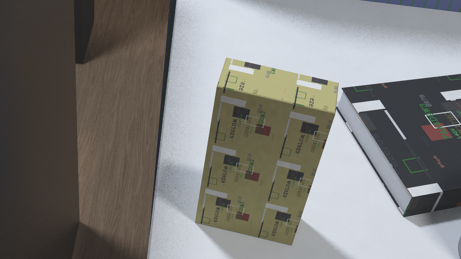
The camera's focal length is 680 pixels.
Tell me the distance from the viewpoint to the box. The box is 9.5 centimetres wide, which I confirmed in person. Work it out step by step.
Actual size ≈ 9.5 cm (as stated)
Edges: (208, 139), (318, 164)
Size in pixels = √((318 − 208)² + (164 − 139)²) = 113 px
Distance from the camera = focal length × actual size ÷ size in pixels = 680 × 9.5 ÷ 113 = 57.2 cm
